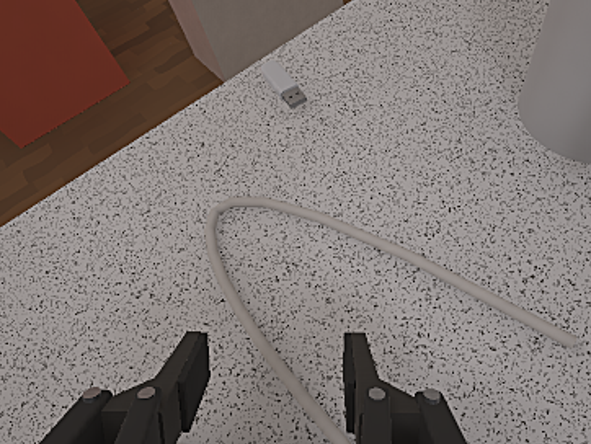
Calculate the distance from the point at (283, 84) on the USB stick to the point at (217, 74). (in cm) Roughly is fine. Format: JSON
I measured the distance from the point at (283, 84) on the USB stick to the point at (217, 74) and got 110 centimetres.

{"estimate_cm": 110}

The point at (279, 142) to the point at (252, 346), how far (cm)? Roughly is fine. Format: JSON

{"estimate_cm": 11}

